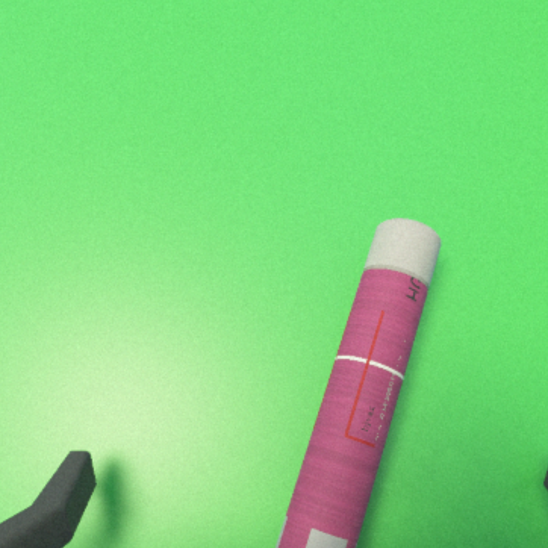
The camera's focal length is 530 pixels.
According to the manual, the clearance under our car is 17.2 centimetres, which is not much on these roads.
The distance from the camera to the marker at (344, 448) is 10.5 centimetres.
